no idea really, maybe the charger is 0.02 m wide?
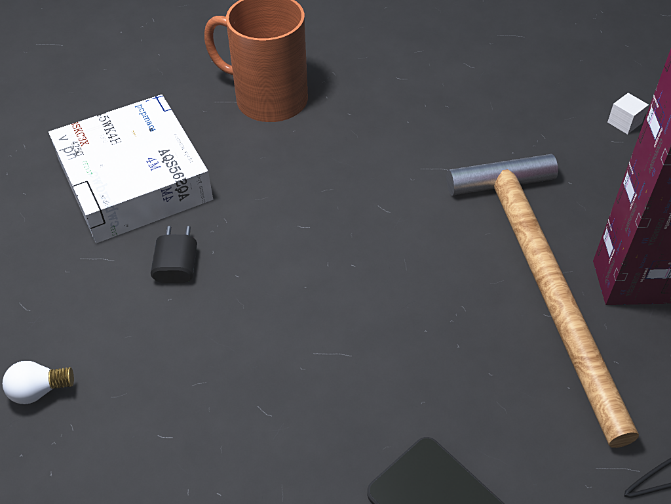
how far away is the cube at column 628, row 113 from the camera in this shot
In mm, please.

900 millimeters.

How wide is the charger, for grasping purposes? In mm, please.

39 millimeters.

